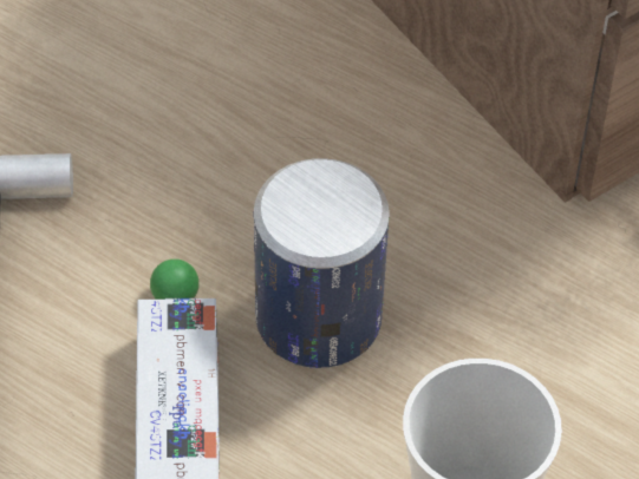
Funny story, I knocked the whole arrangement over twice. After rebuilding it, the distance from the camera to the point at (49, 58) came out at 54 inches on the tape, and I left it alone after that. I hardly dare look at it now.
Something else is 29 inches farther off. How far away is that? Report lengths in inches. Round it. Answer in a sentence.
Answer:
It works out to 83 inches.
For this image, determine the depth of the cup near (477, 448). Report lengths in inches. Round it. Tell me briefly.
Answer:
47 inches from the camera.
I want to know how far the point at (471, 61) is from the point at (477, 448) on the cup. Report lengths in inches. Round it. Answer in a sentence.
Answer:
I get 10 inches.
